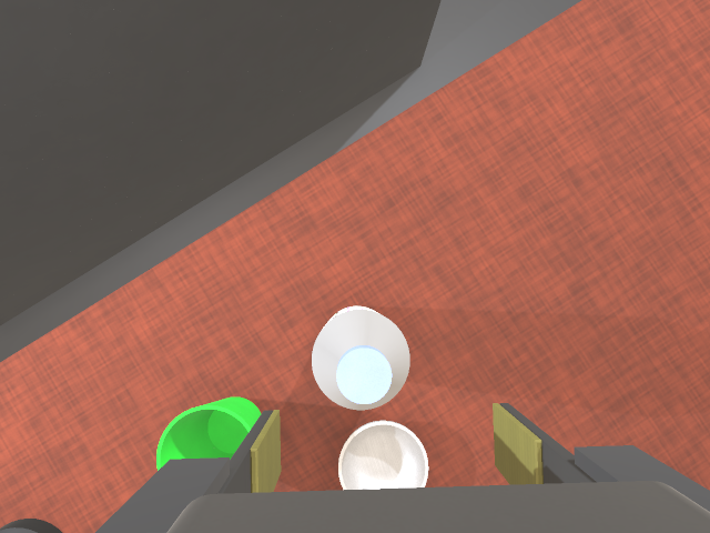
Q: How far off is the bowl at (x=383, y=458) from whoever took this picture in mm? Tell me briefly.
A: Somewhere near 424 mm.
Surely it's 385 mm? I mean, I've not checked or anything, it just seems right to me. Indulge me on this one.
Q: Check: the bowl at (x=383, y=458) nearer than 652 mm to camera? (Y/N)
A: Y
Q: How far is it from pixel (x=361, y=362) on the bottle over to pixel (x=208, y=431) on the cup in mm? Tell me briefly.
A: roughly 258 mm
